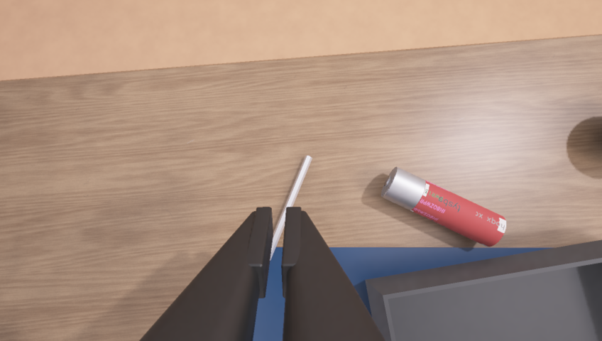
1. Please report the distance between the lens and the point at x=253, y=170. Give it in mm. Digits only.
205
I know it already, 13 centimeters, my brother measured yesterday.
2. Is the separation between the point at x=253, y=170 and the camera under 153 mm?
Yes.
